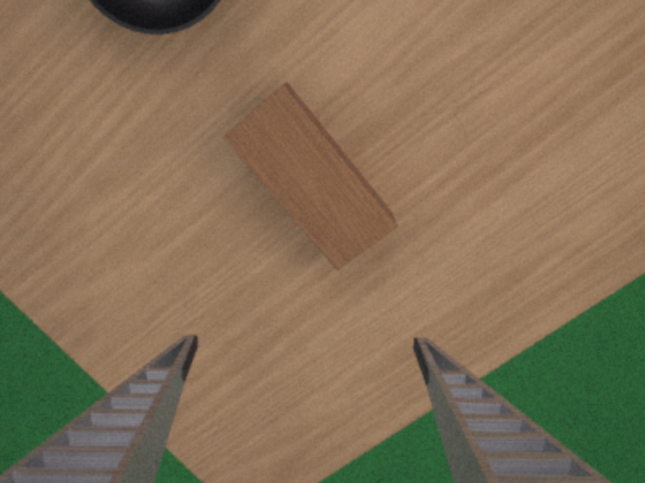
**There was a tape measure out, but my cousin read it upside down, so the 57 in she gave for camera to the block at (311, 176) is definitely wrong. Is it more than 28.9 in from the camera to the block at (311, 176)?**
Nope.

